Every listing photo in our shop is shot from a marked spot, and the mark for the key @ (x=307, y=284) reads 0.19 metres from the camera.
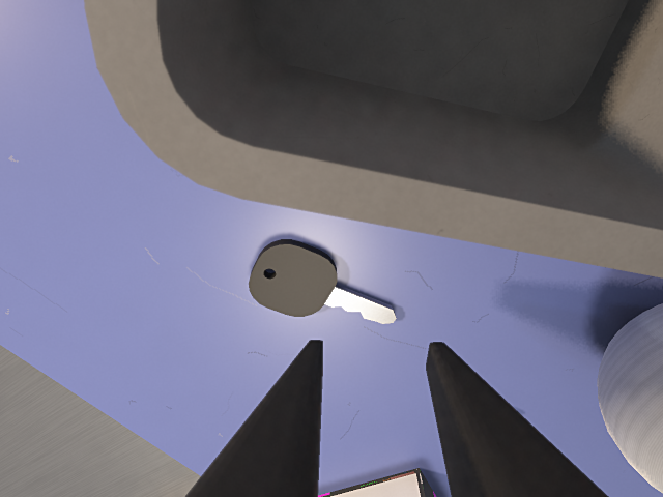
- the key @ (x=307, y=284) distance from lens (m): 0.19
